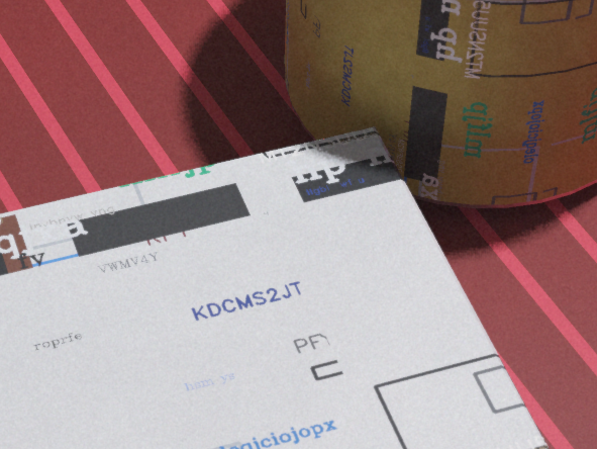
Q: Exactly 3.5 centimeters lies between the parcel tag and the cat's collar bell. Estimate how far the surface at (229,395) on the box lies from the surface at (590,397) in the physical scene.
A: Roughly 6.7 centimeters.
